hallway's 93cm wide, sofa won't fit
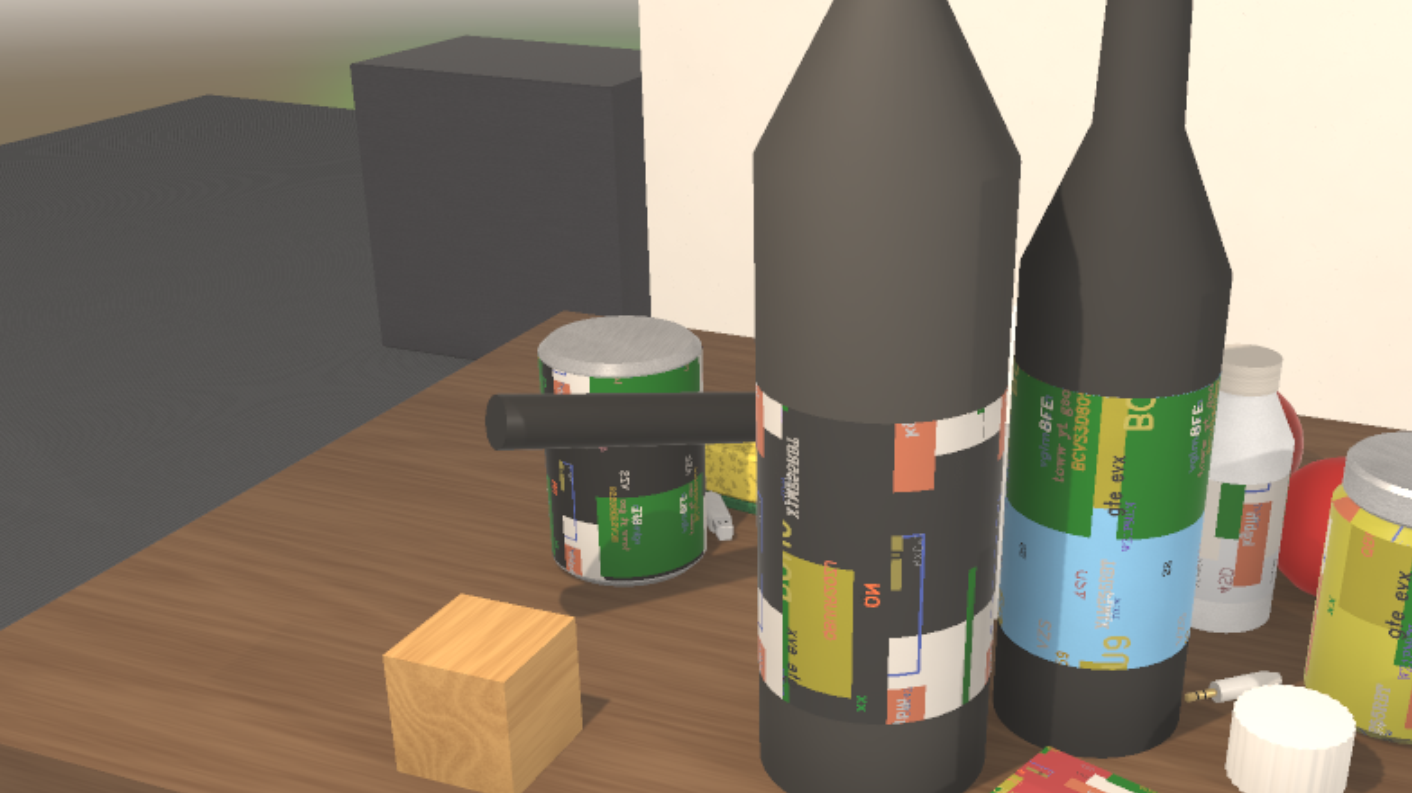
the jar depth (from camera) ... 59cm.
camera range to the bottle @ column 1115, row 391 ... 54cm.
